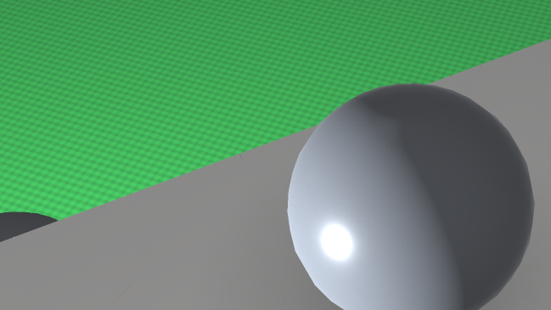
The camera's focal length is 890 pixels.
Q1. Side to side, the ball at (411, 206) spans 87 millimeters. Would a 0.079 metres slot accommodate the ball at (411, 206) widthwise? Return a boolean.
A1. false

